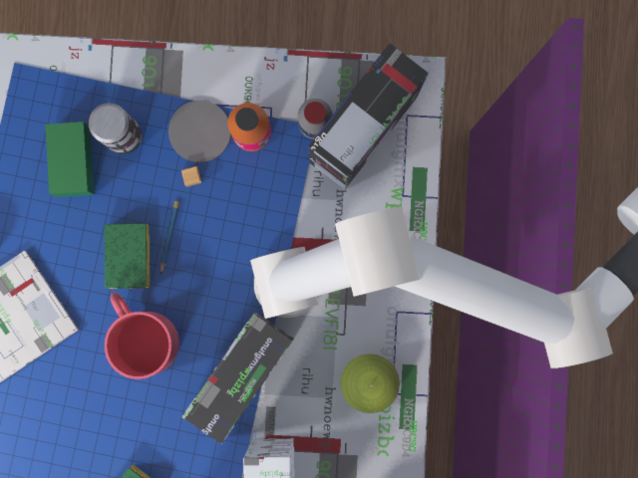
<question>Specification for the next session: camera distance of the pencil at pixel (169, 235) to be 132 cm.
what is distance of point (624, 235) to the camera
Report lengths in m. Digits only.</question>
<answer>2.58</answer>
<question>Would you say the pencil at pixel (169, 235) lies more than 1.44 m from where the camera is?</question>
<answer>Yes.</answer>
